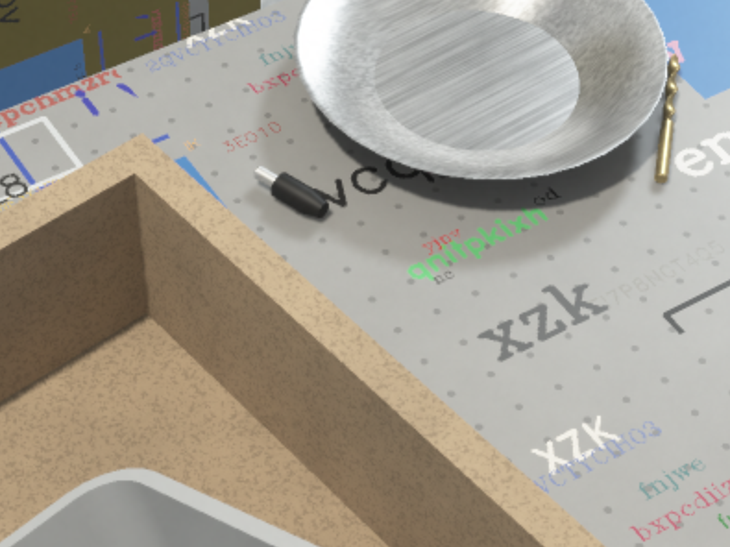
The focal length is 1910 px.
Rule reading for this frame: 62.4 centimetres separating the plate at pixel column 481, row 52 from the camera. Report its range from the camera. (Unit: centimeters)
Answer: 62.4 centimetres.
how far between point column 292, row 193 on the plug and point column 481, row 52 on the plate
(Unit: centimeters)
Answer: 9.1 centimetres.
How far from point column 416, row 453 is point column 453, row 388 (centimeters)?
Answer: 8 centimetres.
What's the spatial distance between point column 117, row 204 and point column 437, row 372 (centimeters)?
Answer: 10.3 centimetres.
